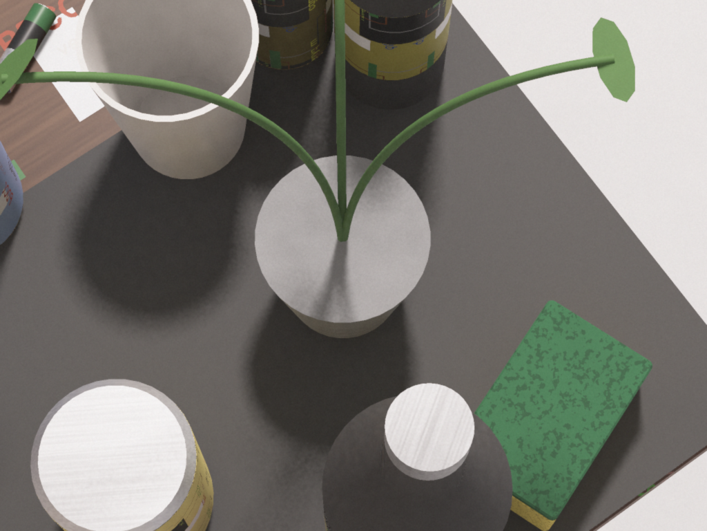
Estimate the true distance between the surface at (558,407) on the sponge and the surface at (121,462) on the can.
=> 0.219 metres
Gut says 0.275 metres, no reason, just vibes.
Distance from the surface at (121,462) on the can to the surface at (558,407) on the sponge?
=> 0.219 metres
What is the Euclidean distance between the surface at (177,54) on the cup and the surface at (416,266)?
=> 0.188 metres
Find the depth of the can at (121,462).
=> 0.775 metres
